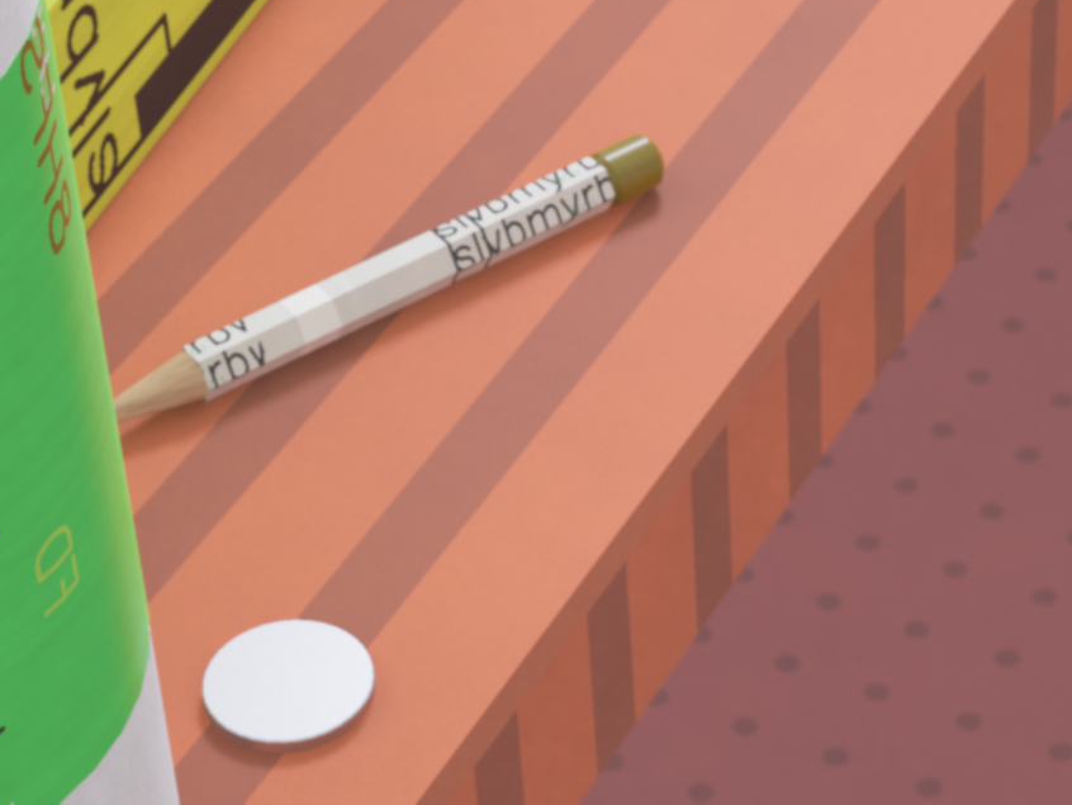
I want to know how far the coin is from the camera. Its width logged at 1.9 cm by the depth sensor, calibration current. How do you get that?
Actual span = 1.9 cm, as given
Endpoints: (203, 687), (374, 687)
Span in the image = 374 - 203 = 171 px
Focal length ~ 3720 px
Distance = focal length * actual span / span in the image = 3720 * 1.9 / 171 = 41.3 cm
